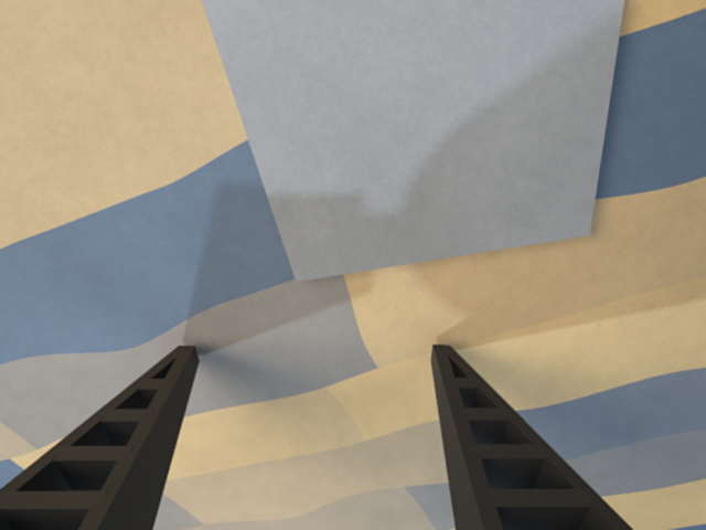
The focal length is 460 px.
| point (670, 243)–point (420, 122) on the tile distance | 66 mm |
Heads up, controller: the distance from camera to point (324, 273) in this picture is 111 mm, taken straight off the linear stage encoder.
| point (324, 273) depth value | 111 mm |
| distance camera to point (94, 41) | 82 mm |
